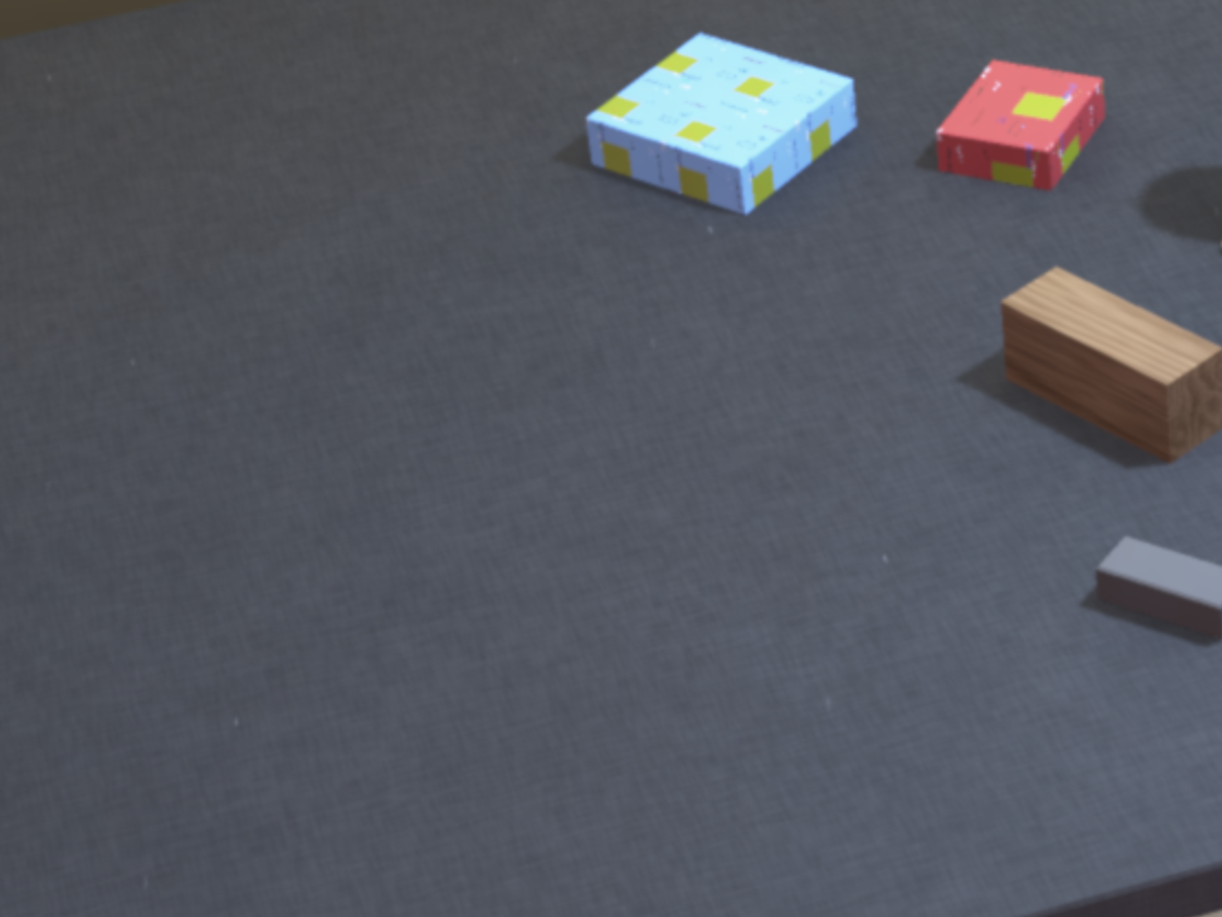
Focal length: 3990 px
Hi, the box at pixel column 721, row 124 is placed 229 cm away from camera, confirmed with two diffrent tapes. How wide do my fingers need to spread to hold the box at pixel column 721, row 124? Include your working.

Distance from the camera = 229.0 cm (from the question)
Endpoints: (623, 92), (820, 153)
Size in pixels = sqrt((820 - 623)^2 + (153 - 92)^2) = 206 px
True size = distance from the camera * size in pixels / focal length = 229.0 * 206 / 3990 = 11.8 cm
